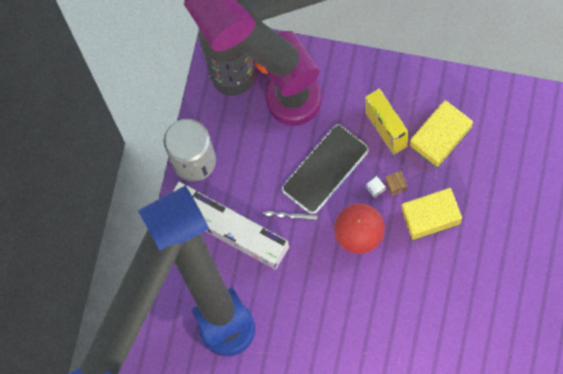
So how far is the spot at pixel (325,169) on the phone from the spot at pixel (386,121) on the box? Approx. 0.14 m
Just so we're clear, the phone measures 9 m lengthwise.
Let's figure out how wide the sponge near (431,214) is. Approx. 0.09 m
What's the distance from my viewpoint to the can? Approx. 2.54 m
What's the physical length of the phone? That 9 m doesn't fit this picture. I'd estimate 0.15 m.
